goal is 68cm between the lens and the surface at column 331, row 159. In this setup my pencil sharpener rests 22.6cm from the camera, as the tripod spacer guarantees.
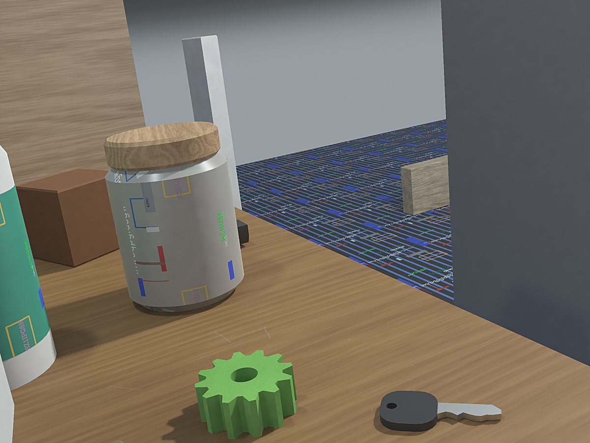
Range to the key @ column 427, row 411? around 23.7cm
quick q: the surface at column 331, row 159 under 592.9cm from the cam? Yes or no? yes
